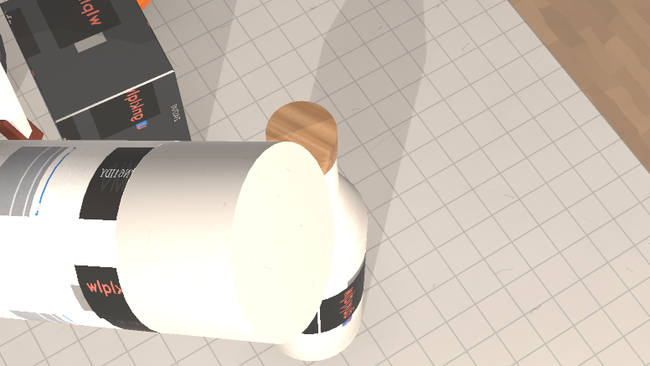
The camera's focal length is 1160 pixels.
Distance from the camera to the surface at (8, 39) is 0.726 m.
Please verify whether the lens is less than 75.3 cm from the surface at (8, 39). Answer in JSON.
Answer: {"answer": true}
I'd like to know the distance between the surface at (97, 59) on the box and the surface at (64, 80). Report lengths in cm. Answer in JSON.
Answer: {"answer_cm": 2}
